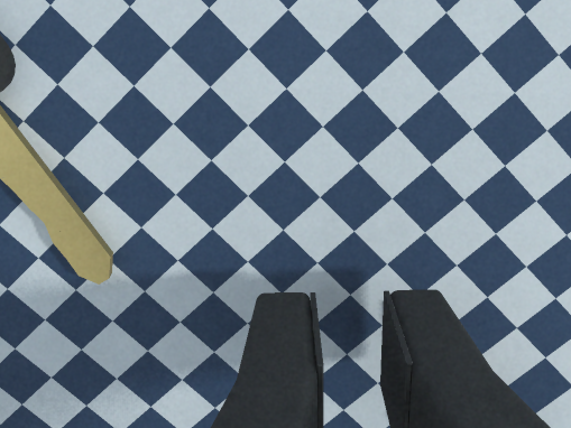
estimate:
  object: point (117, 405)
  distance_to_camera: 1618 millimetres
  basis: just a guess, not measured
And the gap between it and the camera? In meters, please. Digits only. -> 0.121
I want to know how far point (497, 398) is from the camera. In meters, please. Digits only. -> 0.078
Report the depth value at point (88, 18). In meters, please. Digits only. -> 0.097
